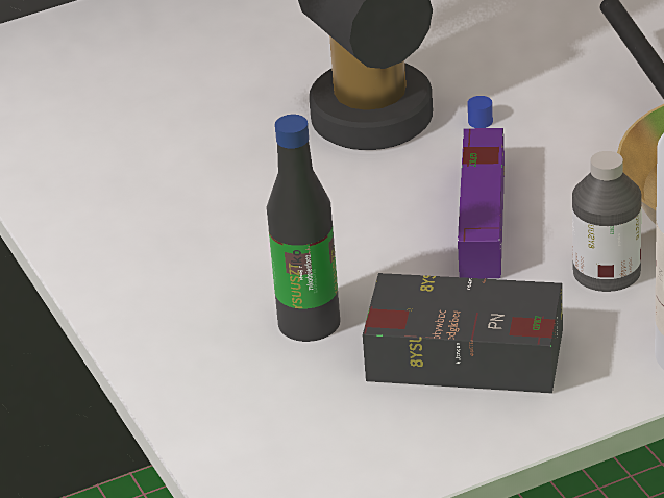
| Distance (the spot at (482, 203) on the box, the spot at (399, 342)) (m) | 0.23 |
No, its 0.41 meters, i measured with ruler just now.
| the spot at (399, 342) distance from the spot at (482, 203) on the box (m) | 0.41 |
